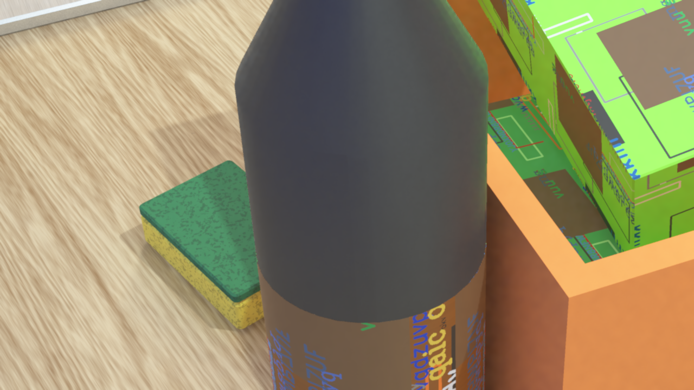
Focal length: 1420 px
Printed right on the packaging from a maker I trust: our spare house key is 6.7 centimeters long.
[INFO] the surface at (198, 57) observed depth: 91.4 centimeters
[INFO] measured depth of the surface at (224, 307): 72.5 centimeters
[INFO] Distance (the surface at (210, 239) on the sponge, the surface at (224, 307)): 3.8 centimeters
